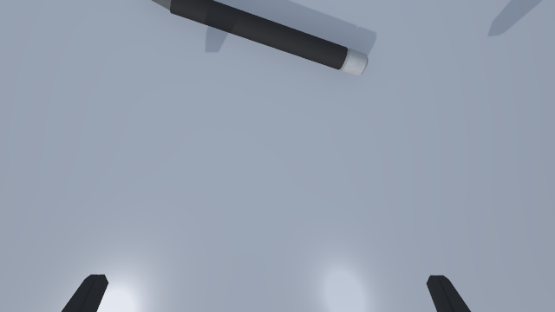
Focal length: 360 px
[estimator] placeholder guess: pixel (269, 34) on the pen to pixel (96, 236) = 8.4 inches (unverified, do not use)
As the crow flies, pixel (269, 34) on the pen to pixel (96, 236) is 4.3 inches.
